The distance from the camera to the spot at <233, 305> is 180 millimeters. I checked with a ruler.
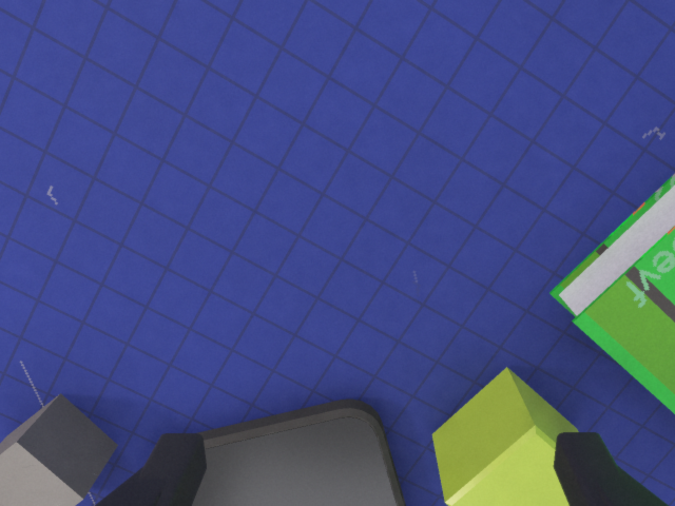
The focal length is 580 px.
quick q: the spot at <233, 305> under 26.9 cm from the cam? yes
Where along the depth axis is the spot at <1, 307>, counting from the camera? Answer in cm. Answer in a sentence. Relative to the camera, the spot at <1, 307> sits at a depth of 18.3 cm.
